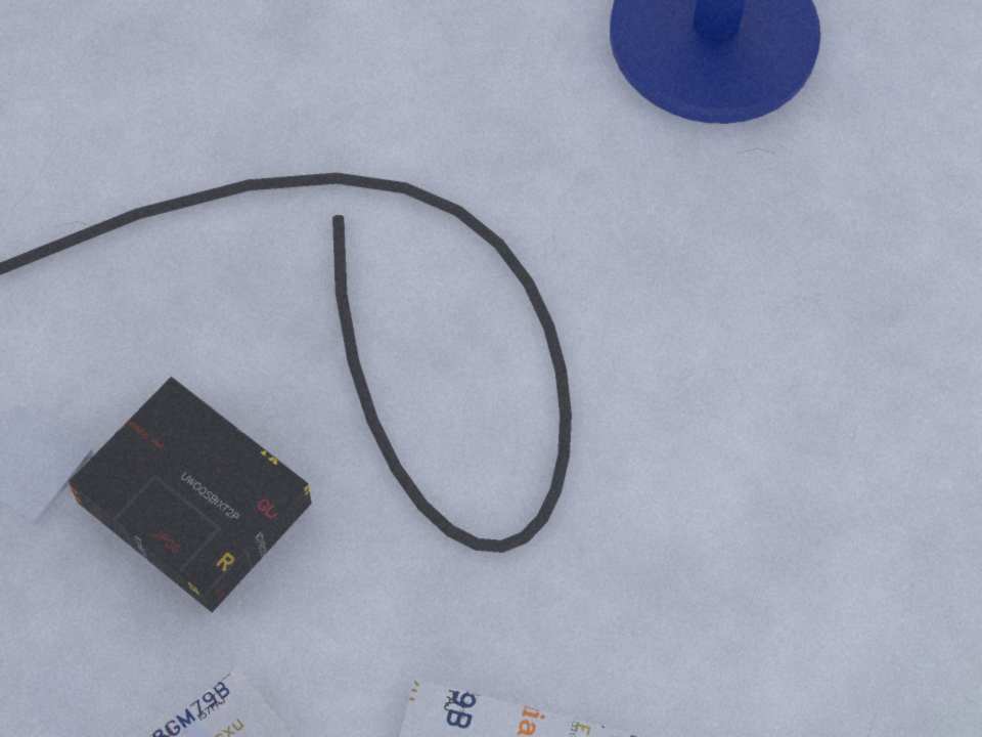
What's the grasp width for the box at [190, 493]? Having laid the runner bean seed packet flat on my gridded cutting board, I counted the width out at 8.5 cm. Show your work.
Distance: about 94.2 cm
Endpoints: (117, 431), (266, 553)
Apparent span = sqrt((266 - 117)^2 + (553 - 431)^2) = 193 px
Focal length: about 1870 px
Actual span = distance * apparent span / focal length = 94.2 * 193 / 1870 = 9.7 cm
